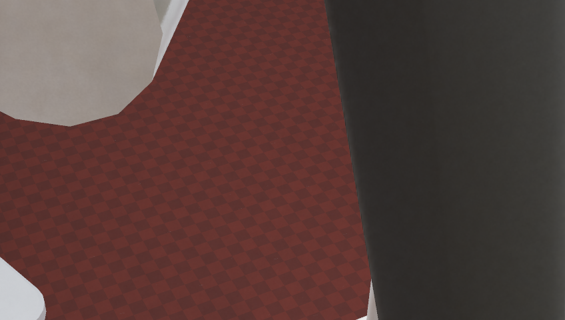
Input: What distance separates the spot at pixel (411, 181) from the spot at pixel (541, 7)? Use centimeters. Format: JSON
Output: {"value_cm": 6}
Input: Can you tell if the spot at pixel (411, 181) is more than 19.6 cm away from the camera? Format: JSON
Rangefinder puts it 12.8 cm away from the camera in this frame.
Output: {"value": false}
